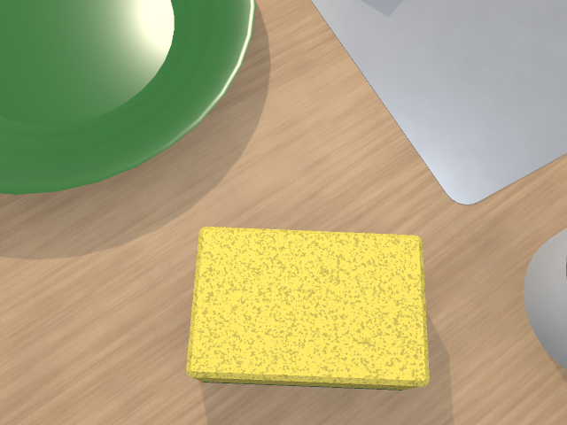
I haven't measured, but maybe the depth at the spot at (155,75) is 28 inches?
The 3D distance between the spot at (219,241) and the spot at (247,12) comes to 5 inches.
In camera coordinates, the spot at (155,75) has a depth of 11 inches.
